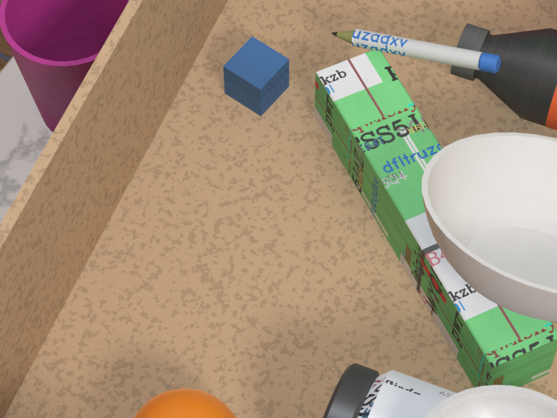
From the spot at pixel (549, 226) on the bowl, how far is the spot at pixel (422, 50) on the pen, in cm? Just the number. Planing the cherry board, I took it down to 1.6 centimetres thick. 11.9
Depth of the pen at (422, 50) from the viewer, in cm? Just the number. 86.5
